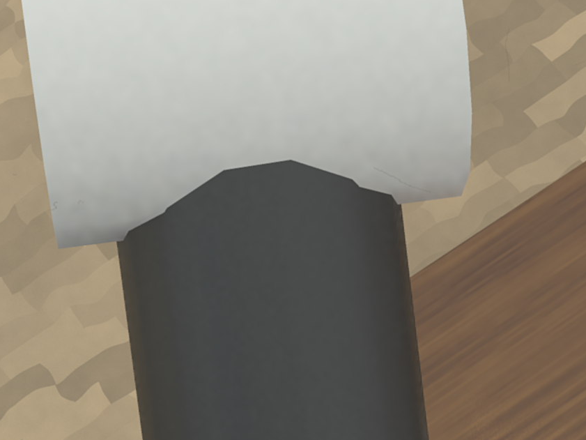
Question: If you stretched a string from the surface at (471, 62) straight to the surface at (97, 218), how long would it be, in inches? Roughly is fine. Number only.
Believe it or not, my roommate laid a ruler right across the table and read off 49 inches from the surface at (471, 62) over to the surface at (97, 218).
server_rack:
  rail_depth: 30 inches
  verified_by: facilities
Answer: 49

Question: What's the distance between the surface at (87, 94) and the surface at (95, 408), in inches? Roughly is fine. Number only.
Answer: 45

